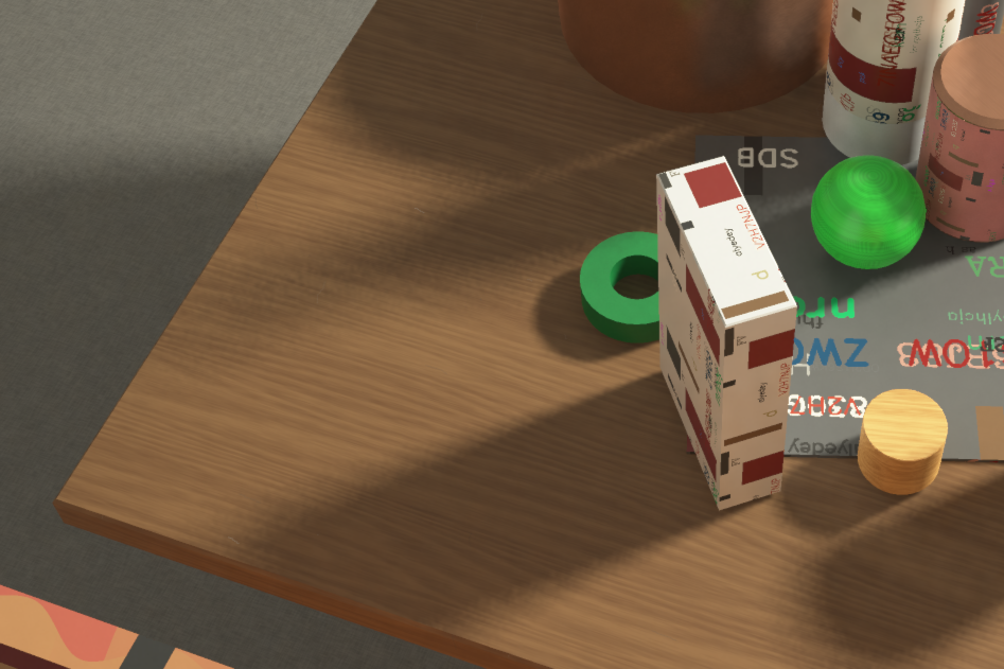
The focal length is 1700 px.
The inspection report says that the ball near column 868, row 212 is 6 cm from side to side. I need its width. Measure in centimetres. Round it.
6 cm
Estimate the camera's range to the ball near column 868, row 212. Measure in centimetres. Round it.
Roughly 89 cm
